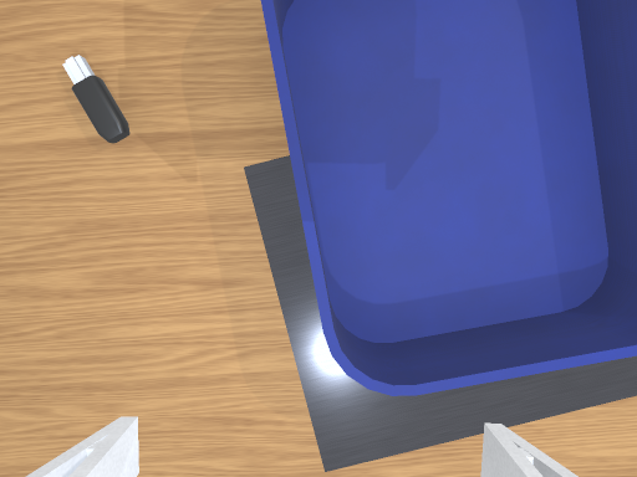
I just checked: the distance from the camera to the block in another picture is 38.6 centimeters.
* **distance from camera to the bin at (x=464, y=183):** 26.7 centimeters
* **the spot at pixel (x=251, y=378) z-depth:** 28 centimeters
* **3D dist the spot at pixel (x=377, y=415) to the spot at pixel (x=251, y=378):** 8.6 centimeters
